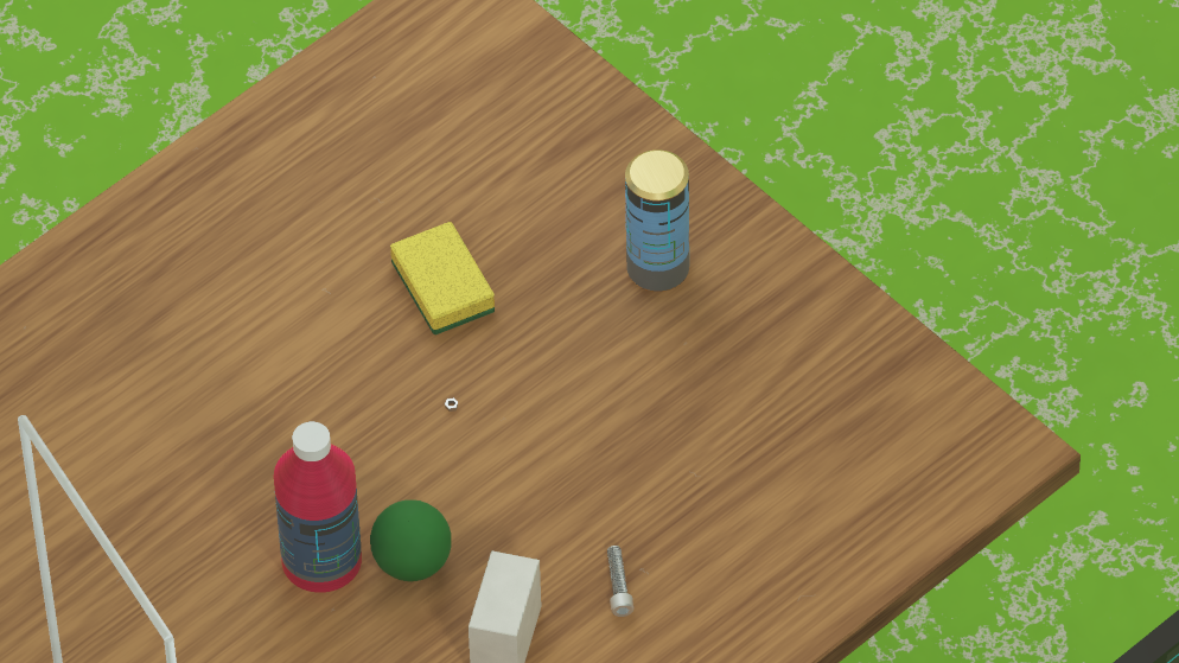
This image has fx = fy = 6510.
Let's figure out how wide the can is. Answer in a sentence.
The width of the can is 0.05 m.
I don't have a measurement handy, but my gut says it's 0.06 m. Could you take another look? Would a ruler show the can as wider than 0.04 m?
yes
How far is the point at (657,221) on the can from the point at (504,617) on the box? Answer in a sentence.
Taking depth into account, the point at (657,221) on the can and the point at (504,617) on the box are 0.4 m apart.
